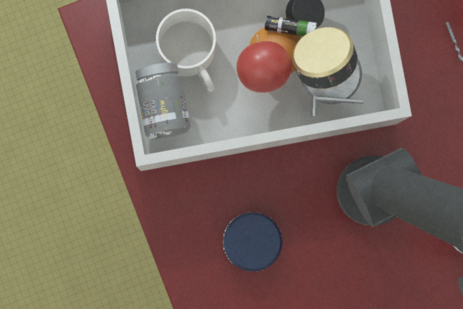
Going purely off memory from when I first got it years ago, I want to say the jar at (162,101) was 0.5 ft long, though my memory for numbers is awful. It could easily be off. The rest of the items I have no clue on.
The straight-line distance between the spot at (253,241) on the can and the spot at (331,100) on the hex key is 0.8 ft.
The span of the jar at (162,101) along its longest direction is 0.3 ft.
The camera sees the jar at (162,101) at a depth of 4.9 ft.
